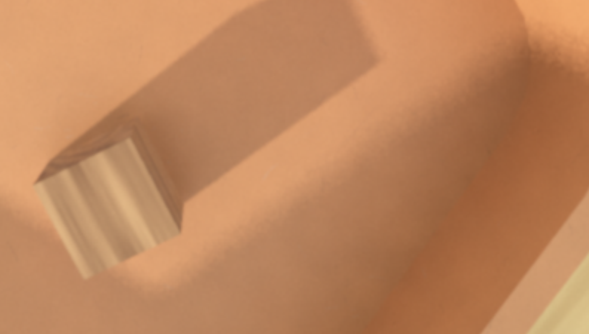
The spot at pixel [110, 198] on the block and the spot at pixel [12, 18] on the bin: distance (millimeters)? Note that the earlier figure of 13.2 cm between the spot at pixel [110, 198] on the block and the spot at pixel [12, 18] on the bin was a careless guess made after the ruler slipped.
53
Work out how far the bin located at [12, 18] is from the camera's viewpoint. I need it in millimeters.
238
